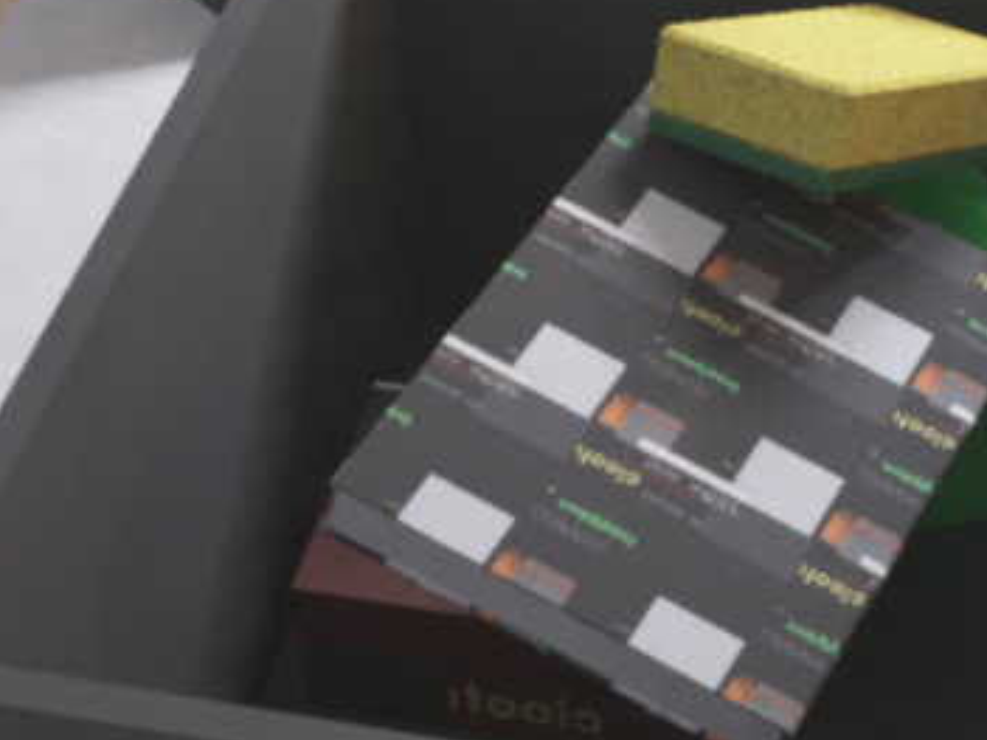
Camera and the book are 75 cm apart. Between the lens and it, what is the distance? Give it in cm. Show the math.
Depth ≈ 75.0 cm (your figure)
No estimate is needed, so the answer is 75.0 cm.
